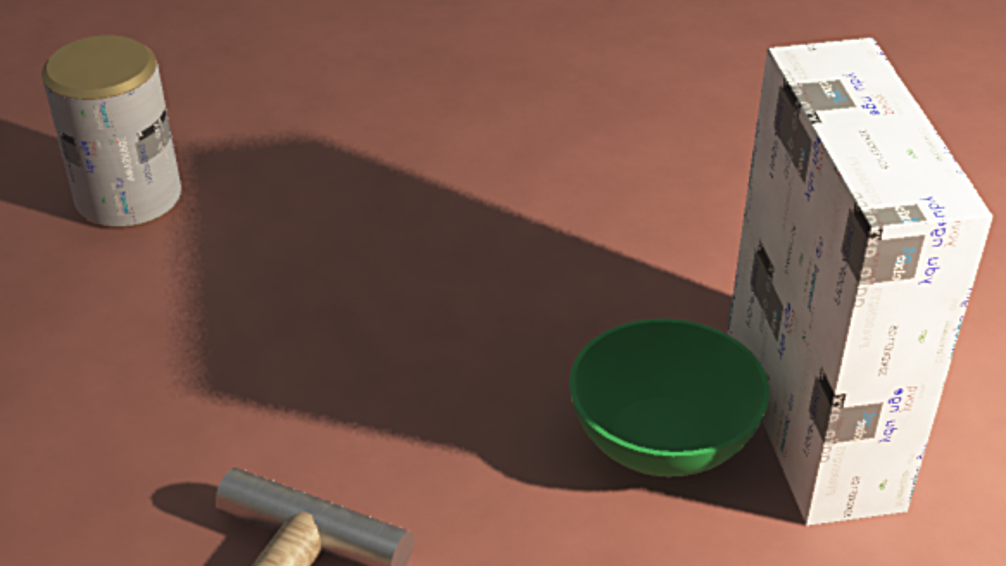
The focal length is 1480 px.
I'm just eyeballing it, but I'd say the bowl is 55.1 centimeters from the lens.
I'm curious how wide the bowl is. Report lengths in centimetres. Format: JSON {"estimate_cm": 11.2}
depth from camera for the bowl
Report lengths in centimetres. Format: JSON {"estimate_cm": 88.6}
